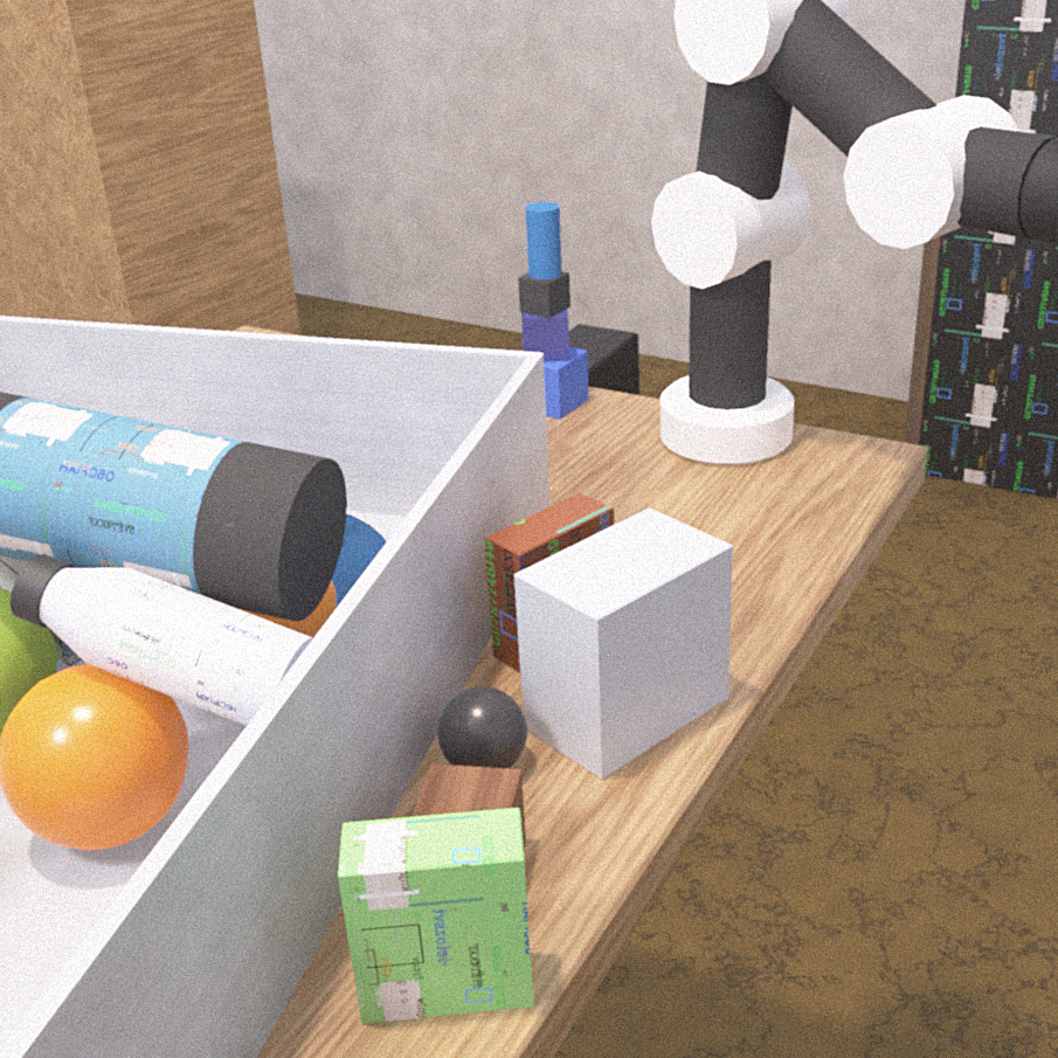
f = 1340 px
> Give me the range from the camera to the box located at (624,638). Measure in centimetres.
around 61.3 cm
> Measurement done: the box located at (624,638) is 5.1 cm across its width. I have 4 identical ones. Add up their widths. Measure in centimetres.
20.4 cm
